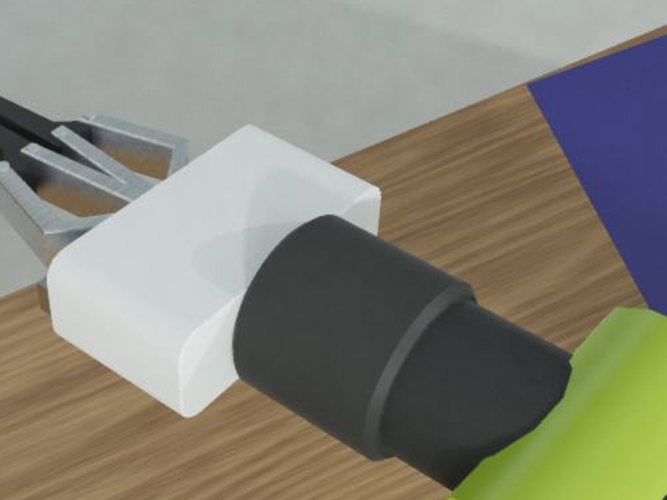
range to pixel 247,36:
187.6cm
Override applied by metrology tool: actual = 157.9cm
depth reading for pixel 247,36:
157.9cm
